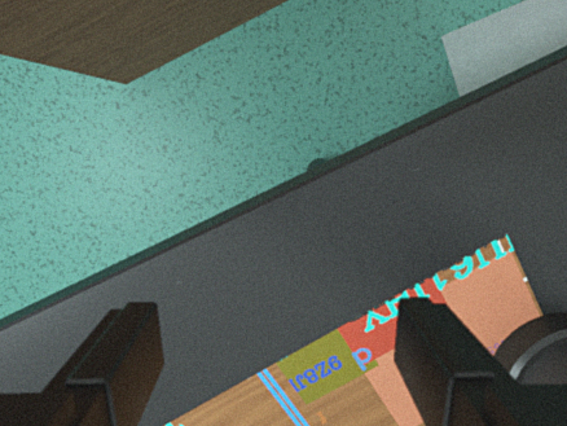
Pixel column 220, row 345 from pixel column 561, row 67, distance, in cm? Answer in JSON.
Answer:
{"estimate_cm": 27.3}
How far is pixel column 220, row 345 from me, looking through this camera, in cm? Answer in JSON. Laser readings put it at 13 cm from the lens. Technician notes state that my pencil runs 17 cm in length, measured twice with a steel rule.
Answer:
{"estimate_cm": 13}
